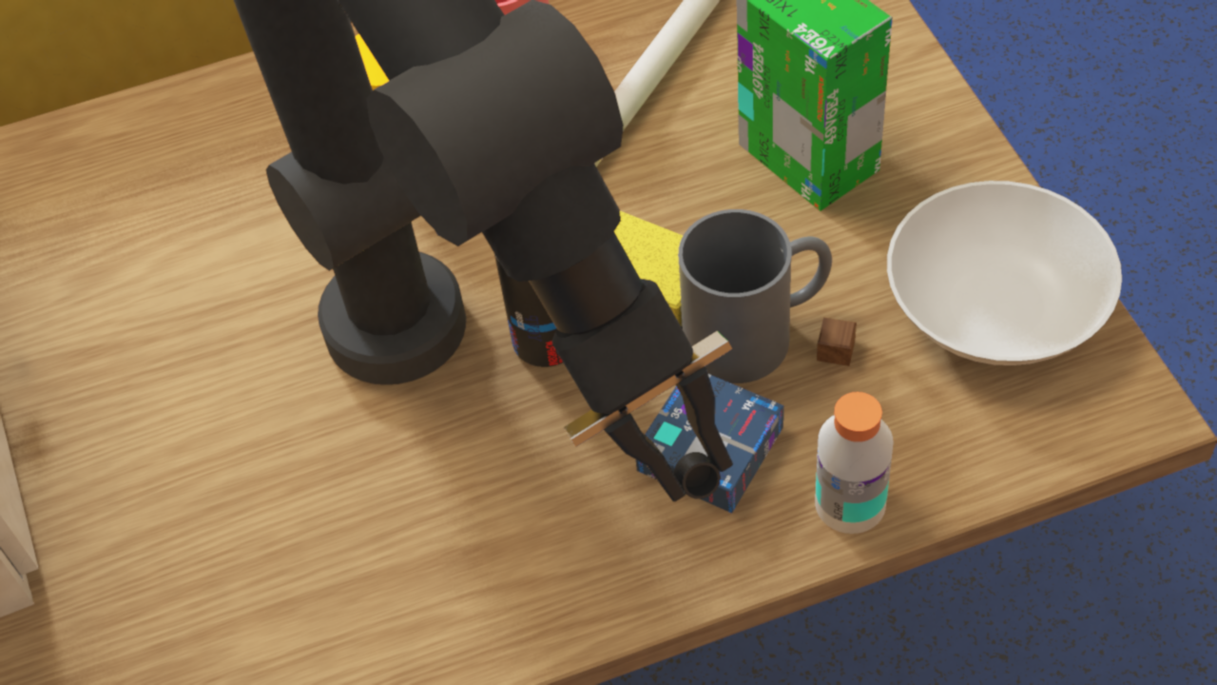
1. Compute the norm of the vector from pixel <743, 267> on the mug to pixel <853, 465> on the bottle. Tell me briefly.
Looks like 8.5 inches.
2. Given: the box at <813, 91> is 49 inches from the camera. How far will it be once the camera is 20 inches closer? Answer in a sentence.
It works out to 29 inches.
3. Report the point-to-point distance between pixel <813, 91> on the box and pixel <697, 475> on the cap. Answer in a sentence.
It comes to 17.2 inches.
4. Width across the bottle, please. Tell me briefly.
1.9 inches
